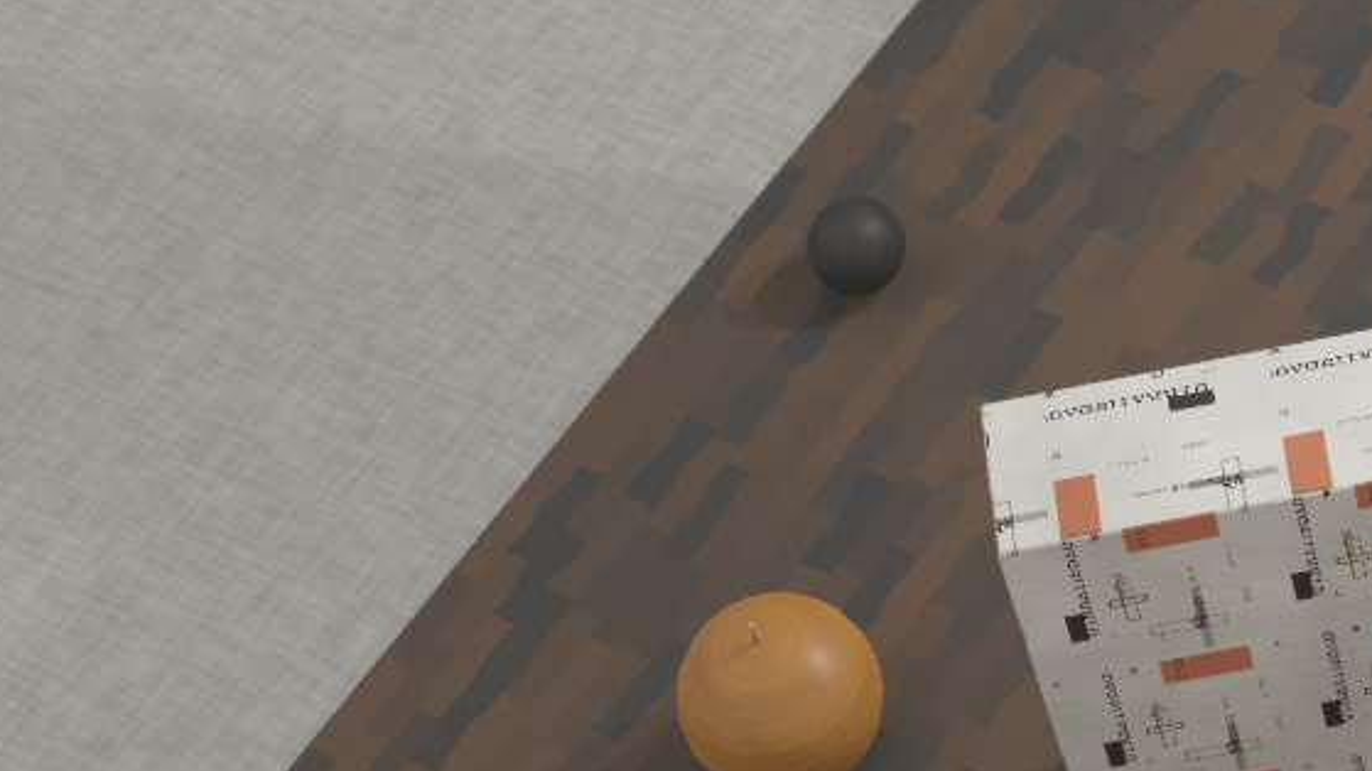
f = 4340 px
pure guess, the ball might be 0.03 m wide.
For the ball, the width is 0.04 m.
